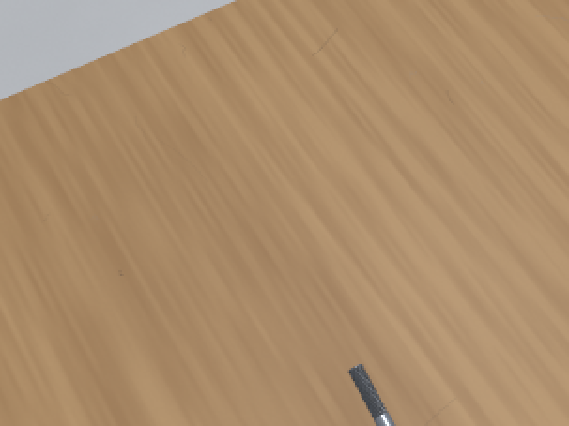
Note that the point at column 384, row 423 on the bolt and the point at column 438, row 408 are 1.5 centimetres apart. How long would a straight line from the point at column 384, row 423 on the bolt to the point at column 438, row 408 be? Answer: Straight line: 1.5 centimetres.
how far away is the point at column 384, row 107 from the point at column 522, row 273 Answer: Straight line: 6.3 centimetres.
